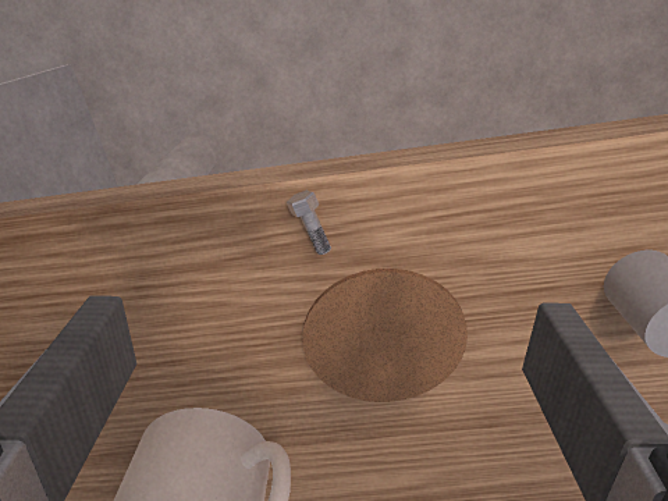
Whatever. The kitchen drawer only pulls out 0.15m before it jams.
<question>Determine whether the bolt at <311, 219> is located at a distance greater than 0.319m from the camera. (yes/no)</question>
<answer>no</answer>
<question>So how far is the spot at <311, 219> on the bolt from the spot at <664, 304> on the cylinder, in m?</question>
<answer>0.164m</answer>
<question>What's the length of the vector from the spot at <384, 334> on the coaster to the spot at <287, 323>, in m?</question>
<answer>0.055m</answer>
